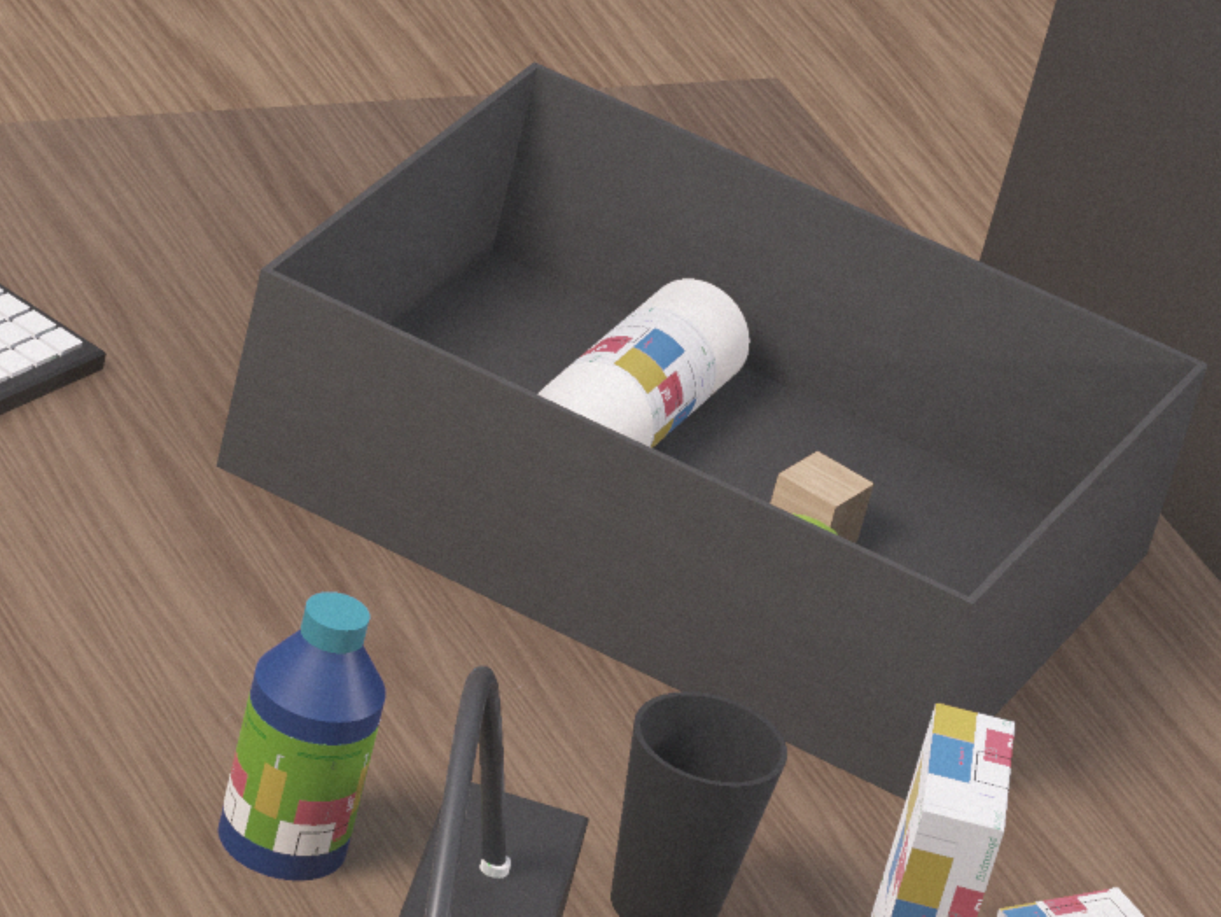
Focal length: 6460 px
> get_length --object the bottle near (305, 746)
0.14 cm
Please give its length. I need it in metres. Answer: About 0.14 m, going by the photo. Is 0.14 cm a typo?
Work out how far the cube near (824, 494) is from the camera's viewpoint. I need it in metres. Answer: 3.3 m
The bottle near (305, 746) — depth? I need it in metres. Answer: 2.97 m
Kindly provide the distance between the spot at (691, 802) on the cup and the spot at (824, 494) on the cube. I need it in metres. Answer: 0.37 m
